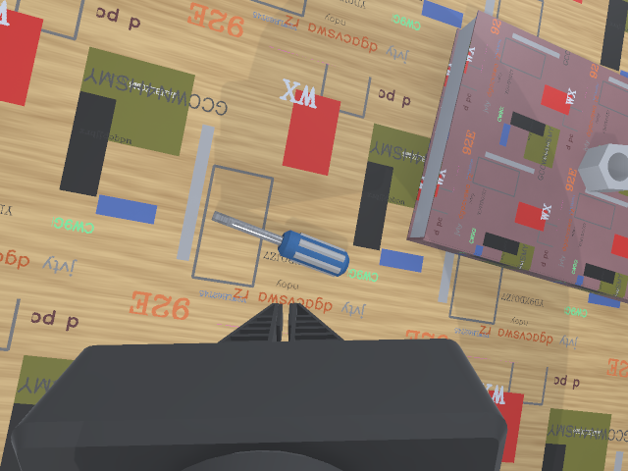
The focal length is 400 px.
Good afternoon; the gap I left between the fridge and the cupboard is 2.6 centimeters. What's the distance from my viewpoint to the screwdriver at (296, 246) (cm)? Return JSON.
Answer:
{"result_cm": 25.4}
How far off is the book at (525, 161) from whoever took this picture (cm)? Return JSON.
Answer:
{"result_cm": 28.7}
